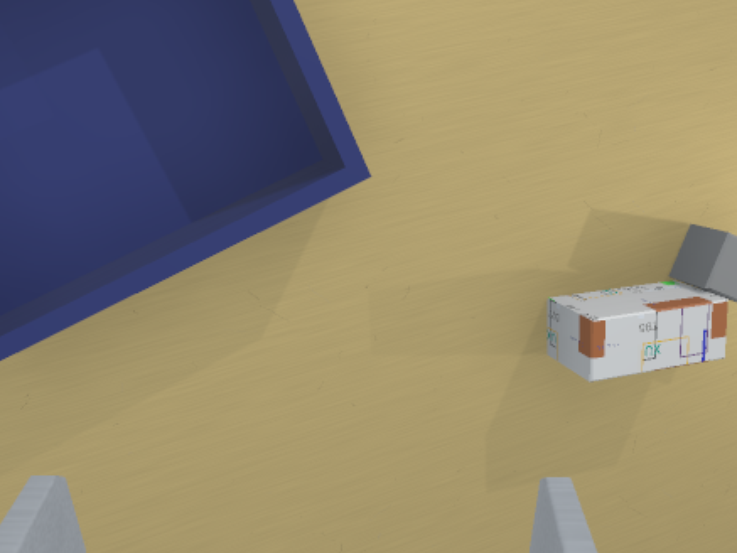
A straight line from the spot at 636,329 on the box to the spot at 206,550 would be 202 mm long.
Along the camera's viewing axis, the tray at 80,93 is 263 mm out.
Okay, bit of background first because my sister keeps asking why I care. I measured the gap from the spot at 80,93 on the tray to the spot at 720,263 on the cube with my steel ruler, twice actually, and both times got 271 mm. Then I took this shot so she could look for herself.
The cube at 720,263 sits 326 mm from the camera.
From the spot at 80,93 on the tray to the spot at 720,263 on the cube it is 271 mm.
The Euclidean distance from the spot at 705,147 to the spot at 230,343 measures 233 mm.
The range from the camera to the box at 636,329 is 309 mm.
